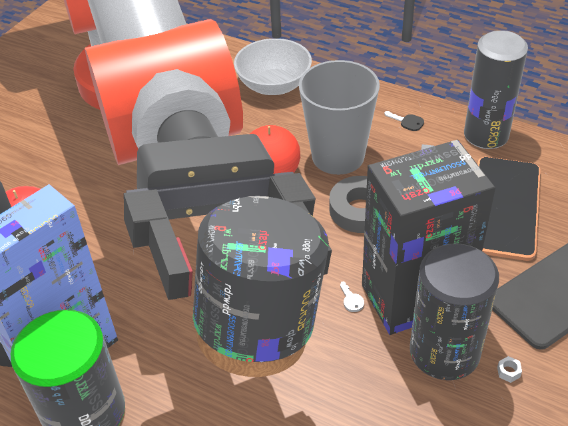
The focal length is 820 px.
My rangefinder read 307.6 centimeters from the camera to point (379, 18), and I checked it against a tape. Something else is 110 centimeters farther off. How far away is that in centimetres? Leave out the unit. 417.6
